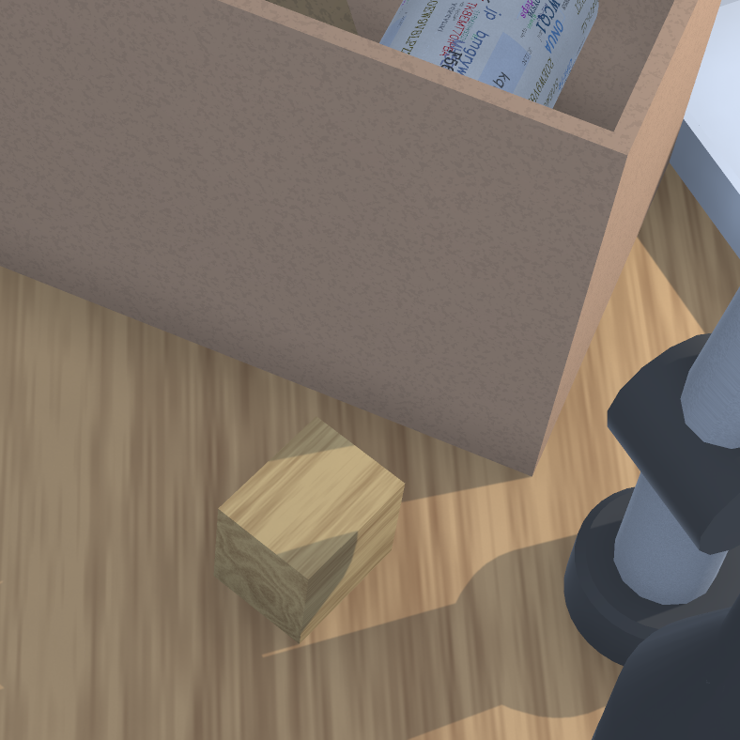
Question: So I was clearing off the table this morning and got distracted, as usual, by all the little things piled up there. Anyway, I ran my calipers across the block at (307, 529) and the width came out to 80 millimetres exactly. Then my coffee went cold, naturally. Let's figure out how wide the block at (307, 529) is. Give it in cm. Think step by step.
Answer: Actual size ≈ 8.0 cm (as stated)
So the width is 8.0 cm.
